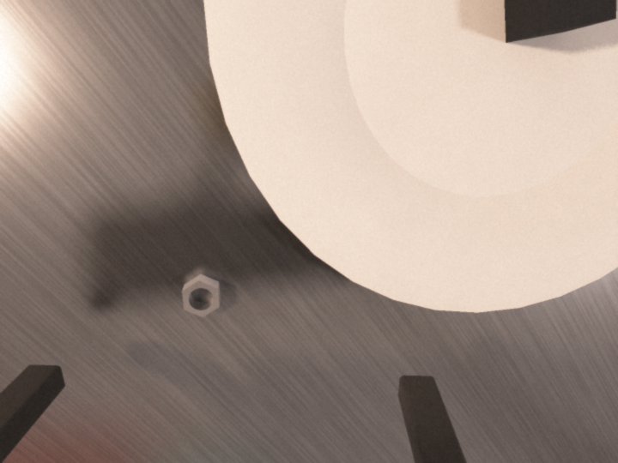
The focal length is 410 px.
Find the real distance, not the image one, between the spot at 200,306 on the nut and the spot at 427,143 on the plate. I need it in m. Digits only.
0.104

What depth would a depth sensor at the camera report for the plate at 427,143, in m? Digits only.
0.152

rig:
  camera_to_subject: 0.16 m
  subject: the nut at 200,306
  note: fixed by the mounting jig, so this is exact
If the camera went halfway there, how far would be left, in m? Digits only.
0.08

